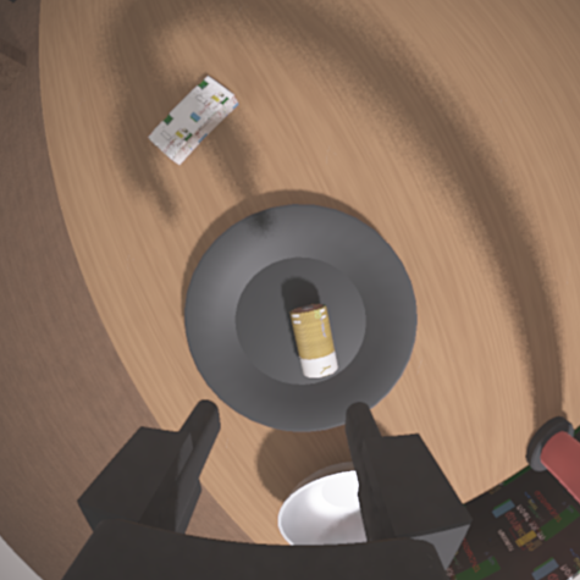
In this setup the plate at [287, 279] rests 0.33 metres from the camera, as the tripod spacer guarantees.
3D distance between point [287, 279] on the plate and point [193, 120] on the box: 0.211 metres.
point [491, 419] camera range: 0.341 metres.
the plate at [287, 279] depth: 0.33 metres.
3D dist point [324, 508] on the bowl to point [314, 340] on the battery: 0.283 metres.
